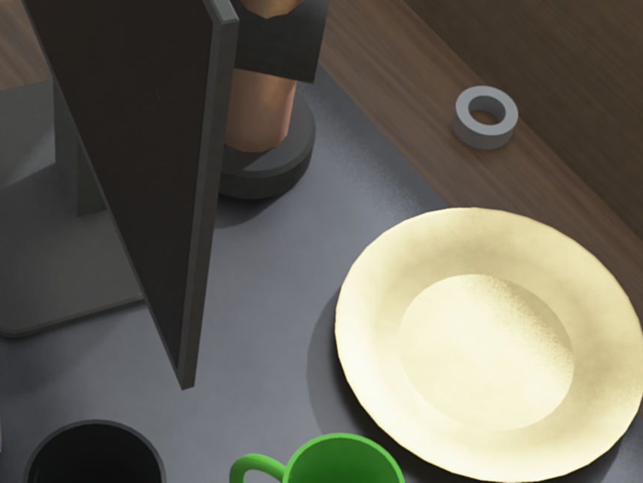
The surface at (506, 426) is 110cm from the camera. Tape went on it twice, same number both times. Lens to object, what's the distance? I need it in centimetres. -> 110
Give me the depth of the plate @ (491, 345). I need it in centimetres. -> 113.8
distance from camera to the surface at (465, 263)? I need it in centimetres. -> 117.5
